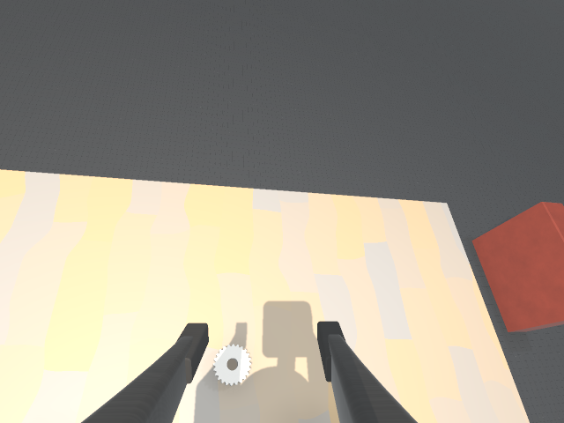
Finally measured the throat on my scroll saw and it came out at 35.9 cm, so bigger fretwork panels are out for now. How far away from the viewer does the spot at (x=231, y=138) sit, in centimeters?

Estimated at 138.6 cm.

